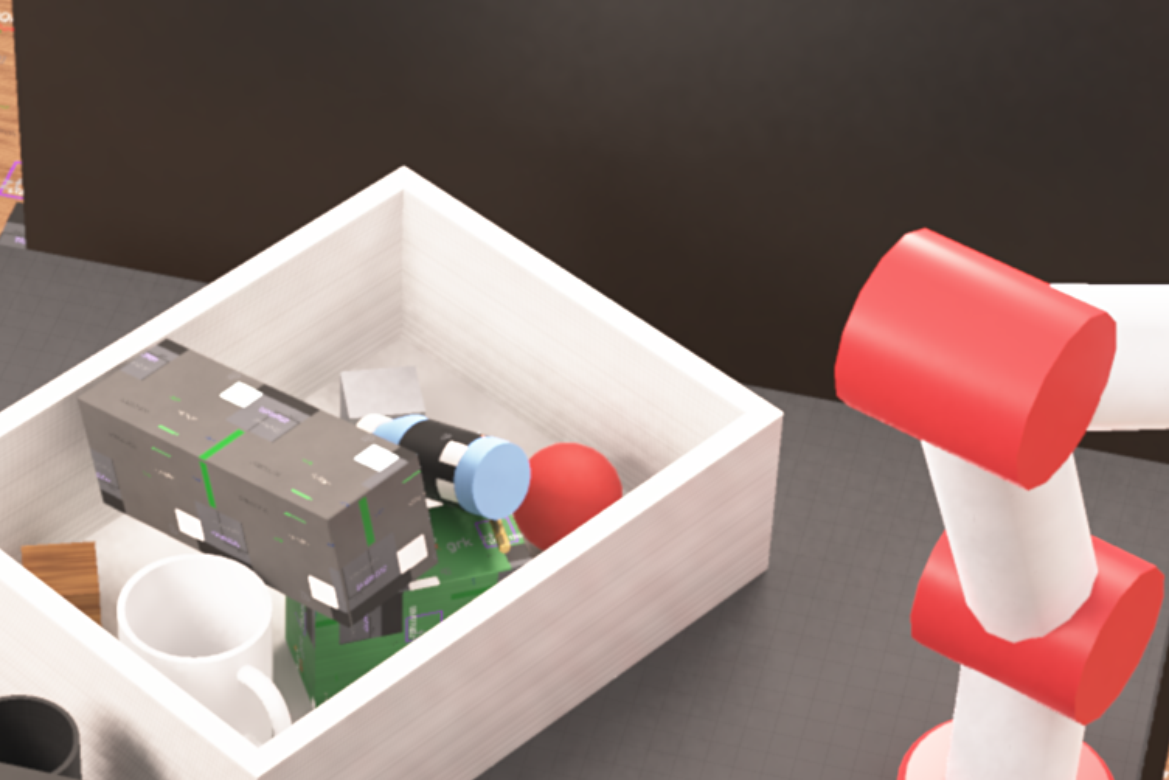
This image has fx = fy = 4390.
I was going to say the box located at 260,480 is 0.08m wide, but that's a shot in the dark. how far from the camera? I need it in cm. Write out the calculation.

Real span ≈ 9.5 cm
Endpoints: (219, 555), (297, 400)
Apparent span = √((297 − 219)² + (555 − 400)²) = 174 px
Depth = focal length × real span / apparent span = 4390 × 9.5 / 174 = 239.7 cm
